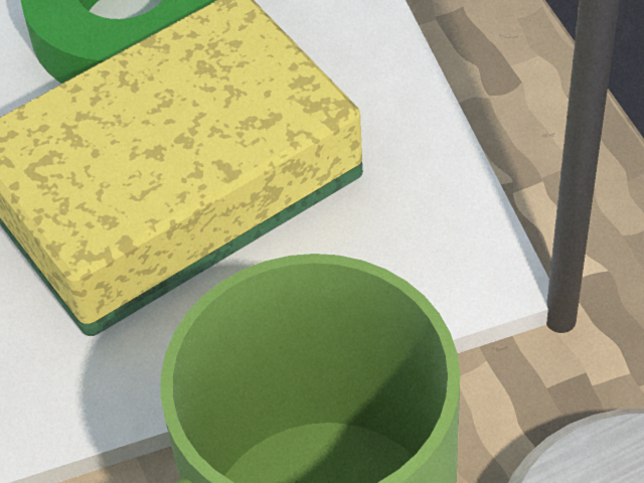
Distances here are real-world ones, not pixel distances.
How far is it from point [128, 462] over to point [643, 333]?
16 cm
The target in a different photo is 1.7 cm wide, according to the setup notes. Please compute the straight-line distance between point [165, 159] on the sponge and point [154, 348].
5.7 cm
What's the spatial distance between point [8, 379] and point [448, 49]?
19.1 cm
